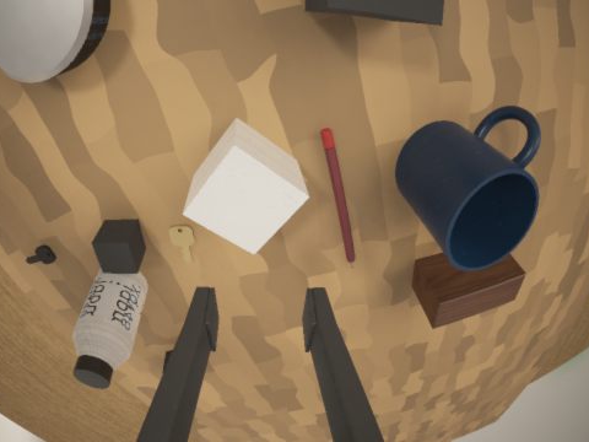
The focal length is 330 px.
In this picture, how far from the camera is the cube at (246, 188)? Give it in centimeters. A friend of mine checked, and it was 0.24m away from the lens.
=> 24 centimetres
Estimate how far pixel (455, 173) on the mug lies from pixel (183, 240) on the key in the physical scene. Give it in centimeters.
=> around 27.8 centimetres
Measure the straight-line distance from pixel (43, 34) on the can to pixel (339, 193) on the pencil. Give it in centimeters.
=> around 30.4 centimetres
